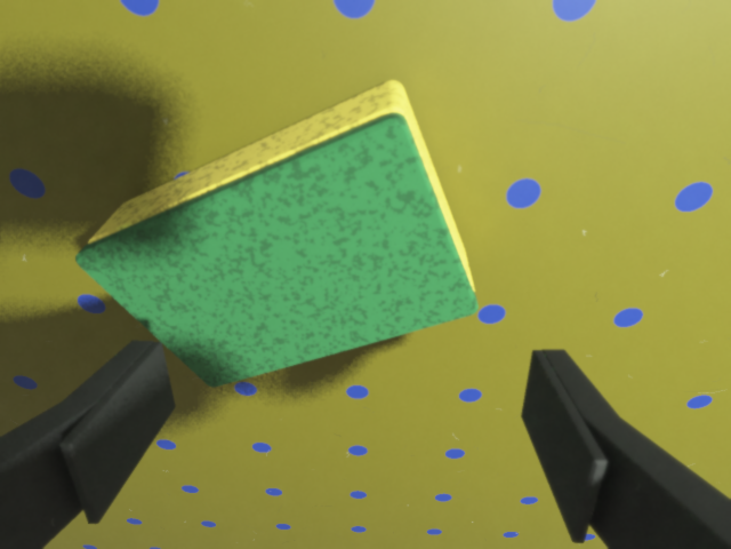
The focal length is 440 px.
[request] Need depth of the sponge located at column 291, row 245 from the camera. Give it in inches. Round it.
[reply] 5 inches.
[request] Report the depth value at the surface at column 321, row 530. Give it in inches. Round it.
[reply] 12 inches.
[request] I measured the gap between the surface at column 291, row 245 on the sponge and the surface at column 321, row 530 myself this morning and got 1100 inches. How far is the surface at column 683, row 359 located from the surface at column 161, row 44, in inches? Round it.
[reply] 9 inches.
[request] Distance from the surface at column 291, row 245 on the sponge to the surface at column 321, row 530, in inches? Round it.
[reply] I think there's been a mix-up: it looks like 11 inches, not 1100 inches.
